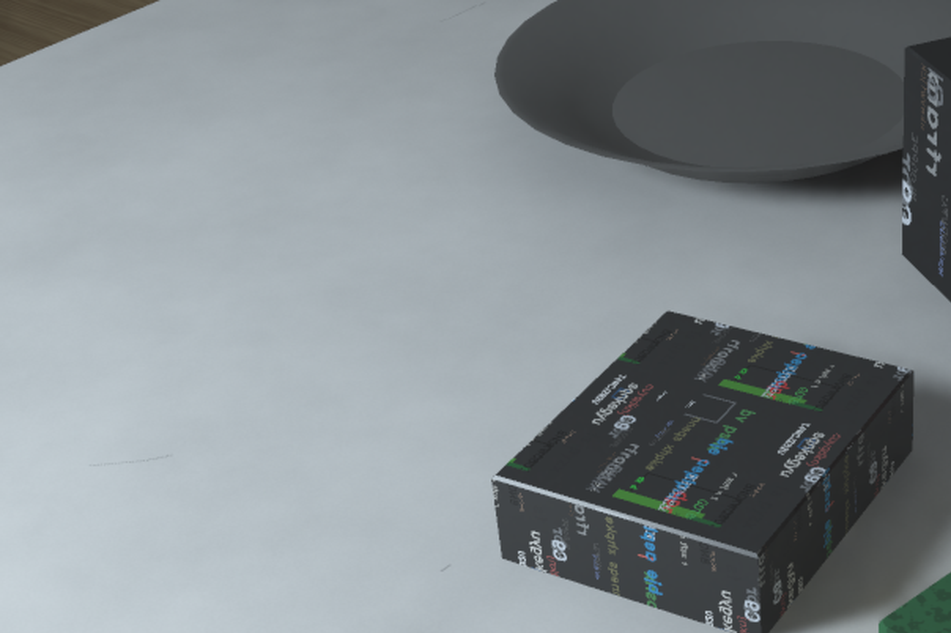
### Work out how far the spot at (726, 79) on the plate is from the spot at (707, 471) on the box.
Roughly 28.6 cm in a straight line.

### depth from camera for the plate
The depth is 73.8 cm.

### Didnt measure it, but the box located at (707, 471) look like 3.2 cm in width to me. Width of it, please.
Somewhere near 8.4 cm.

